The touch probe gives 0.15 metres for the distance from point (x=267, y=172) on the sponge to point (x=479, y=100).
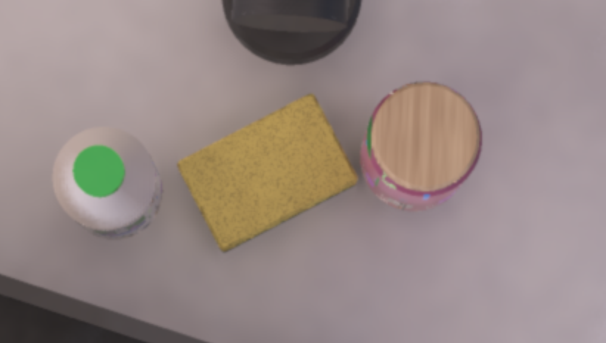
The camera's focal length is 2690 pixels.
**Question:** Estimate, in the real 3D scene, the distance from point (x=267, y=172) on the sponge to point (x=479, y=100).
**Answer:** 0.15 metres.

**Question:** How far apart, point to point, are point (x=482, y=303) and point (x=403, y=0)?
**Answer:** 0.21 metres.

